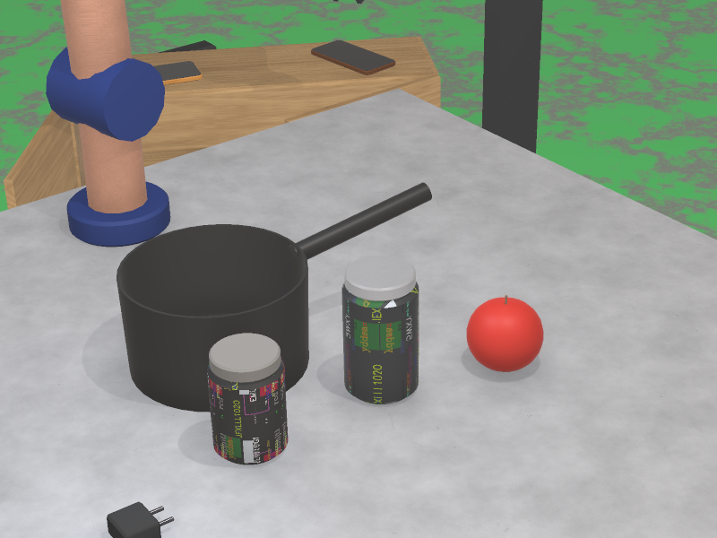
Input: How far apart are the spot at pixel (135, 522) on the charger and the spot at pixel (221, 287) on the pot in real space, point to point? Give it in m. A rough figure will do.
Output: 0.4 m
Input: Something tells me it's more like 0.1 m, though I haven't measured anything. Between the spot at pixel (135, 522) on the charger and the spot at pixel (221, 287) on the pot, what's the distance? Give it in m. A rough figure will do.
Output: 0.4 m
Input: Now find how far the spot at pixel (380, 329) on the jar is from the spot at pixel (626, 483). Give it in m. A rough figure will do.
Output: 0.3 m
